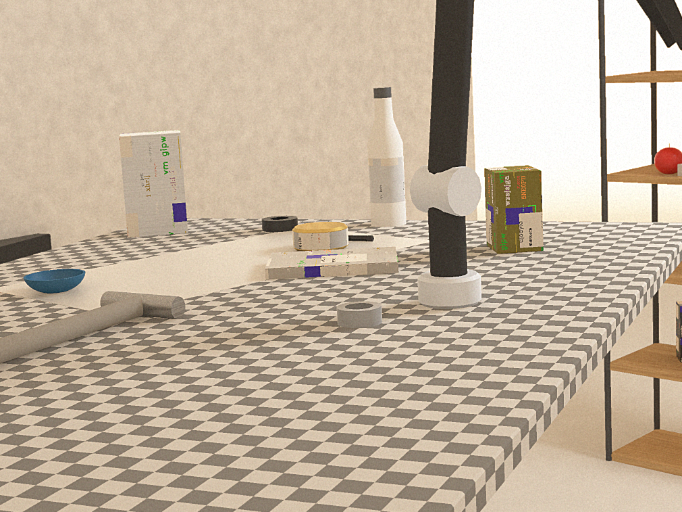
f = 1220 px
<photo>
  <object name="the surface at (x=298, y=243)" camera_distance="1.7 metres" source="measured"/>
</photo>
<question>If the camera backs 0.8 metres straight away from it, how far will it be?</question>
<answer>2.5 metres</answer>
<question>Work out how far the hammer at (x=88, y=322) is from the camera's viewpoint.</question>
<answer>1.26 metres</answer>
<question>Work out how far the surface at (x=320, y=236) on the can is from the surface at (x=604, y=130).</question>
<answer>1.3 metres</answer>
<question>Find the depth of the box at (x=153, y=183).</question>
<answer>1.91 metres</answer>
